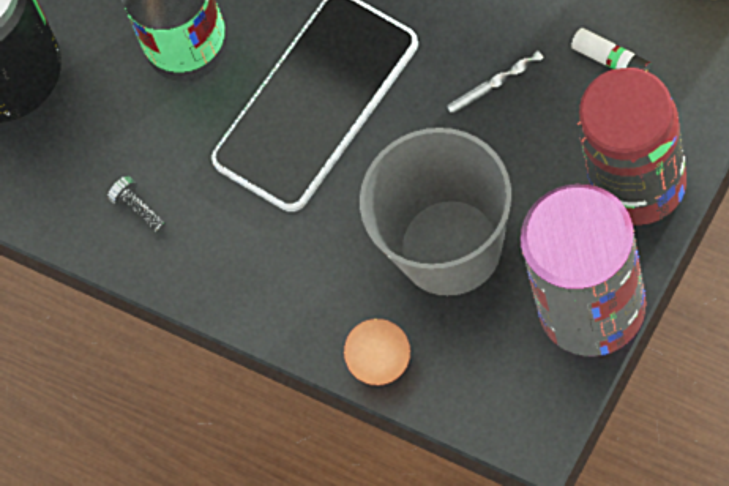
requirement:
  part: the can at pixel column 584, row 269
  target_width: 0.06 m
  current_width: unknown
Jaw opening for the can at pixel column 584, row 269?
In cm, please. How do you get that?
Distance from the camera ≈ 224.7 cm
Edge pixels: (530, 280), (638, 259)
Apparent size = √((638 − 530)² + (280 − 259)²) = 110 px
Focal length ≈ 3820 px
Real size = distance from the camera × apparent size ÷ focal length = 224.7 × 110 ÷ 3820 = 6.5 cm
